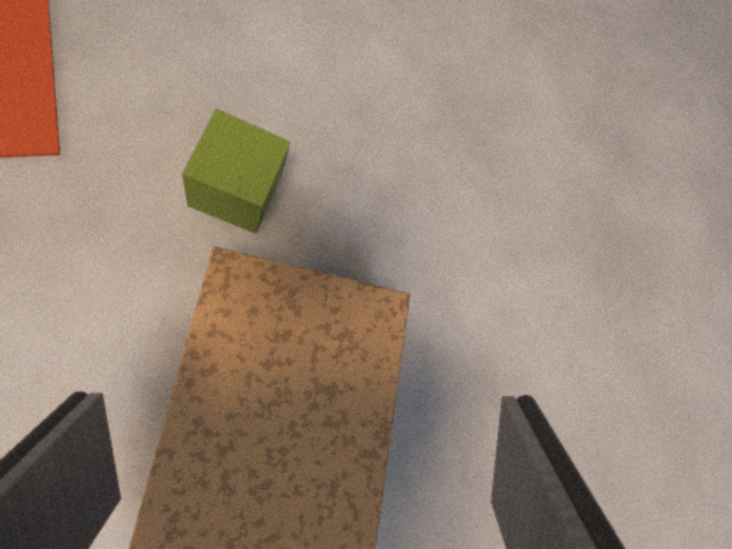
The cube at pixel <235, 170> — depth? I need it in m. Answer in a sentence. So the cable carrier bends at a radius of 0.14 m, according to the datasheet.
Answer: Measured from the camera, the cube at pixel <235, 170> is 0.17 m away.
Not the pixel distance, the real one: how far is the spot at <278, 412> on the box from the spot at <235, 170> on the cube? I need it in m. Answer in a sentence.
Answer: In the real scene, the spot at <278, 412> on the box and the spot at <235, 170> on the cube are separated by 0.084 m, point to point.
